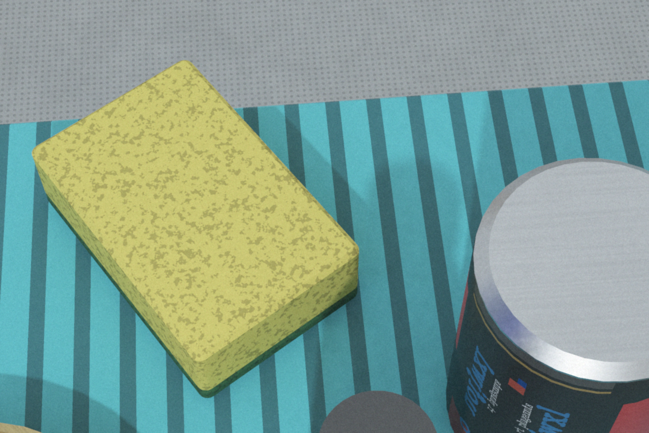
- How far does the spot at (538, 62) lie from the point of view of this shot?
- 1.645 metres
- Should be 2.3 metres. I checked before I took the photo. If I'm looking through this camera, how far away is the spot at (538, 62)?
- 2.3 metres
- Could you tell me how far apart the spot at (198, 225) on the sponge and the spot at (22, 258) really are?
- 0.112 metres
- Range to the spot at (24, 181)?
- 0.716 metres
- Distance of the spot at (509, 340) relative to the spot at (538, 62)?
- 1.852 metres
